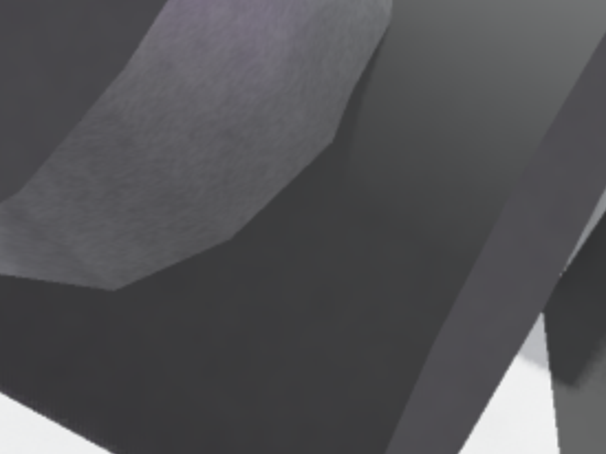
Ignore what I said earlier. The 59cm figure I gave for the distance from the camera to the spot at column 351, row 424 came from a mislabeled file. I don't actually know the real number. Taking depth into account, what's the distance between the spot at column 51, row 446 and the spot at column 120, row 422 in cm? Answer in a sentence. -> The 3D distance between the spot at column 51, row 446 and the spot at column 120, row 422 comes to 42.6cm.
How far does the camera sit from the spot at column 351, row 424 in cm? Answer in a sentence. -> The spot at column 351, row 424 has a depth from the camera of 61.4cm.
